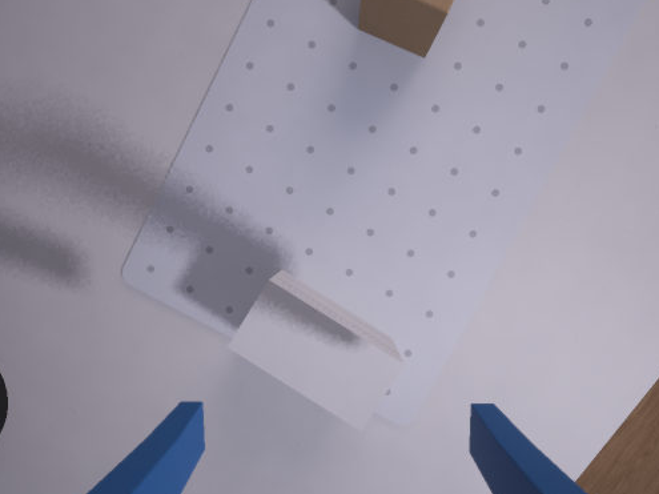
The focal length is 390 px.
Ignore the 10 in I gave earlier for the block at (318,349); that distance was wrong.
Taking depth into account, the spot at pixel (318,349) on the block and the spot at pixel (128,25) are 9 in apart.
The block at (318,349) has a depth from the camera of 8 in.
